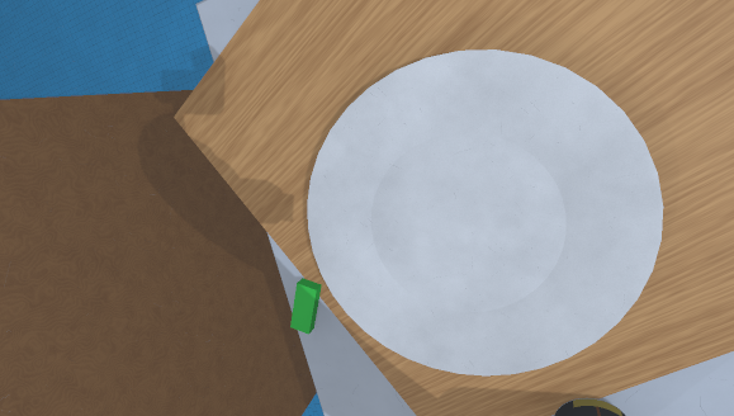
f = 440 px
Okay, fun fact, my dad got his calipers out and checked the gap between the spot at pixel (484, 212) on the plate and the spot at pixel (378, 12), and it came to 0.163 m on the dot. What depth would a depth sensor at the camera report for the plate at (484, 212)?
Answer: roughly 0.333 m
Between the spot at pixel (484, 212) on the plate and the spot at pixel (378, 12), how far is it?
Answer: 0.163 m
